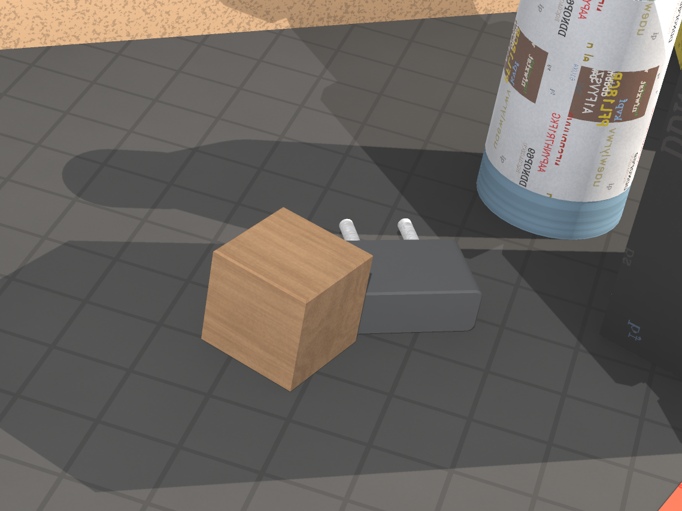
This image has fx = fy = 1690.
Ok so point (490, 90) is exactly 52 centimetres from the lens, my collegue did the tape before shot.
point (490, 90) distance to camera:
52 centimetres
